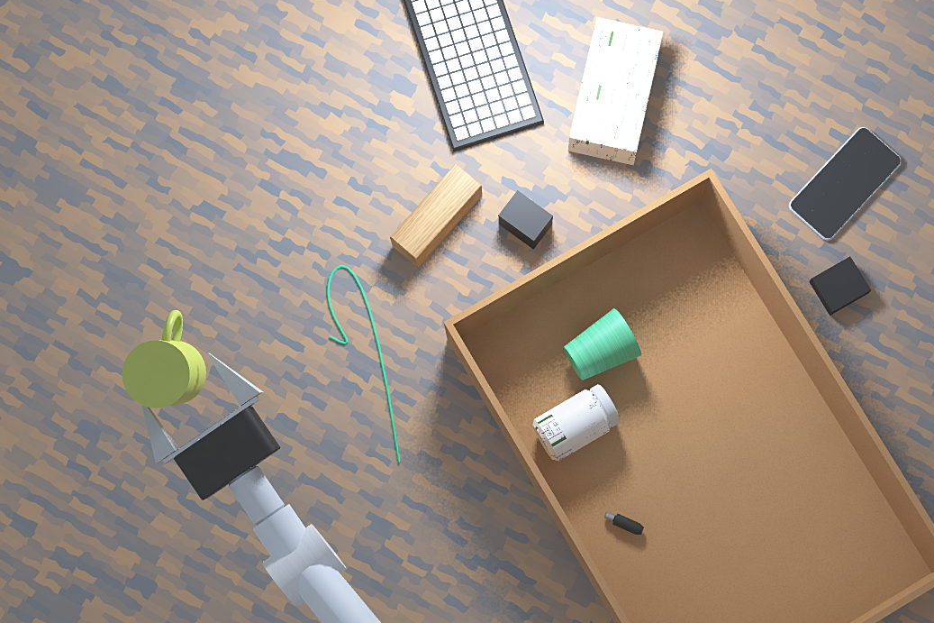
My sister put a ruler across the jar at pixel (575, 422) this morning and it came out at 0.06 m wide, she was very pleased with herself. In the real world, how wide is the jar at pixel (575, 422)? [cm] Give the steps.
Physical span: about 6.0 cm (your figure)
Answer: 6.0 cm
